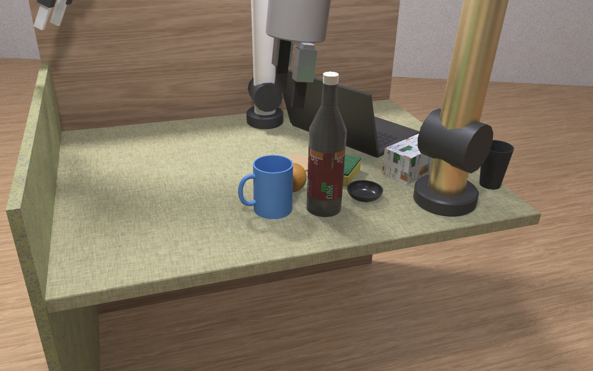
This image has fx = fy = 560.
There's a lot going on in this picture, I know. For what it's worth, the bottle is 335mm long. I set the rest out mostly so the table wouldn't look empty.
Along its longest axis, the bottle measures 335mm.
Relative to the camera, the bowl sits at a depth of 1406mm.
